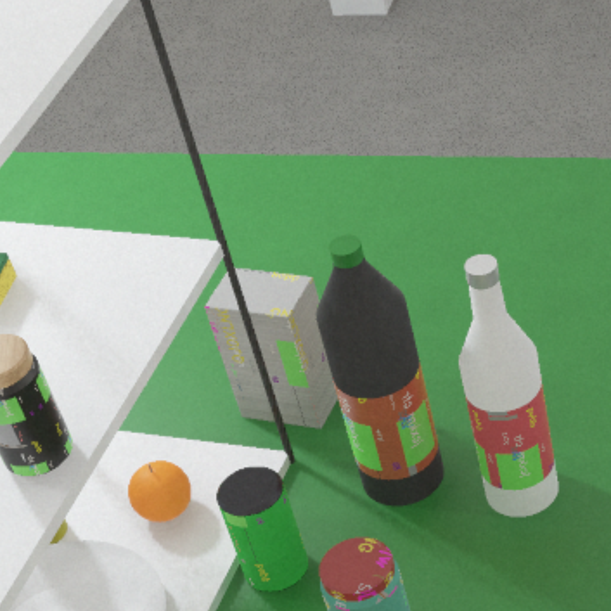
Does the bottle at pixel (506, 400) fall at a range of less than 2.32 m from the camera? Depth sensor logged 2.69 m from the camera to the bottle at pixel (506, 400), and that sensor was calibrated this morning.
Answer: No.
